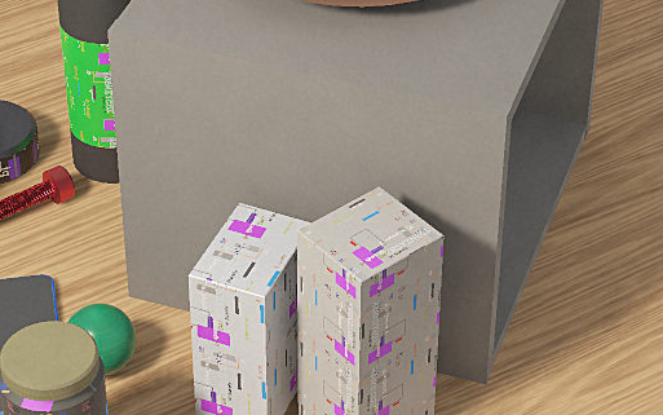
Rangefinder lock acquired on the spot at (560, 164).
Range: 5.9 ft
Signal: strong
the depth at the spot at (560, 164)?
5.9 ft.
